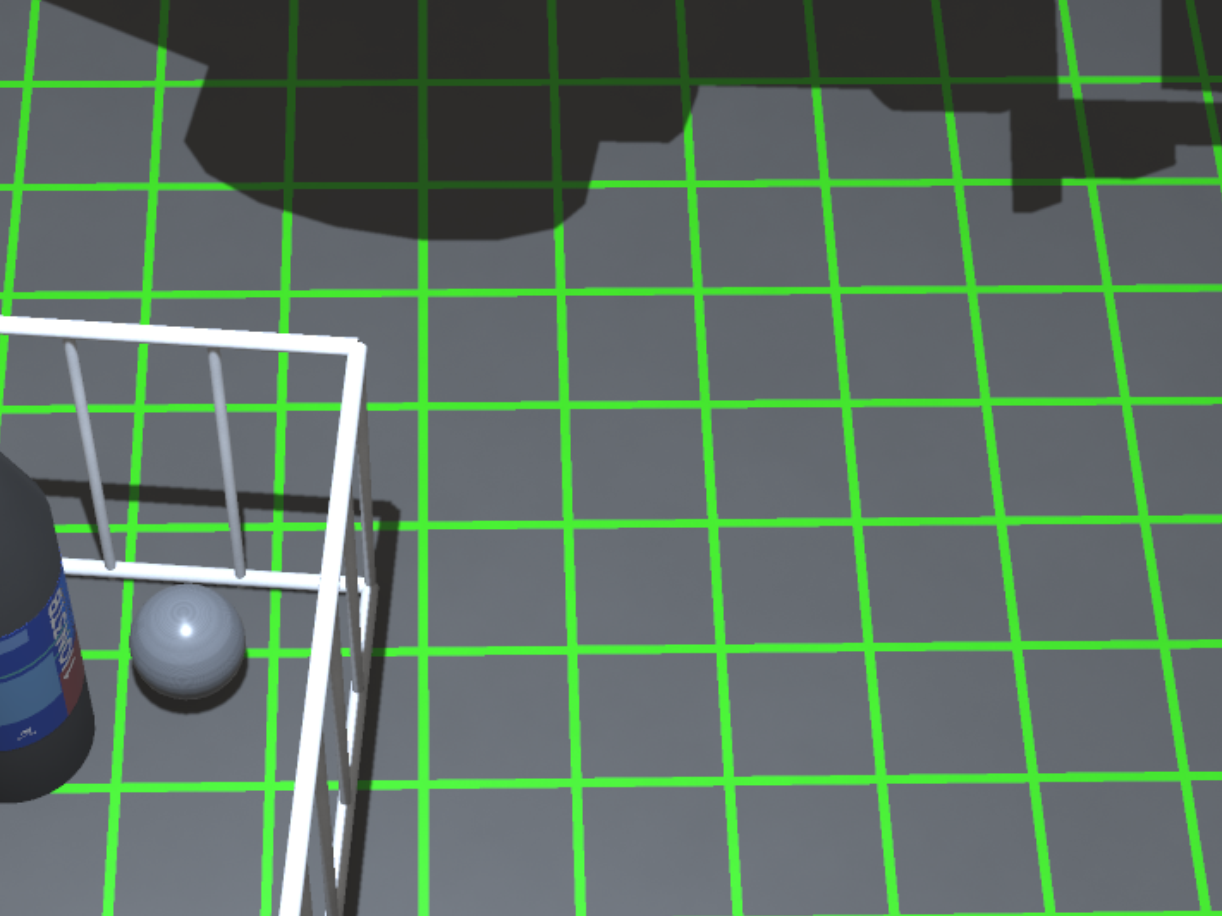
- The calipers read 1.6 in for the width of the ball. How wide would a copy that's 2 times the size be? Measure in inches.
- That would be 3.2 in.
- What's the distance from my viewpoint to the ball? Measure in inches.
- The depth is 42.5 in.
